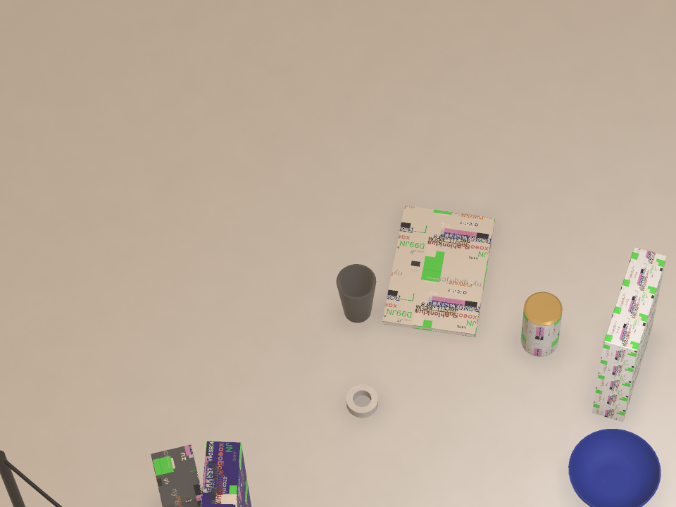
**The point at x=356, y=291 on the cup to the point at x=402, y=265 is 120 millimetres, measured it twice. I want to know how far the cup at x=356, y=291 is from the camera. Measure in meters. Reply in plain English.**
The depth is 4.31 m.

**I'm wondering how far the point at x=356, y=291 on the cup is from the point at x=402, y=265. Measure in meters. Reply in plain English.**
I get 0.12 m.

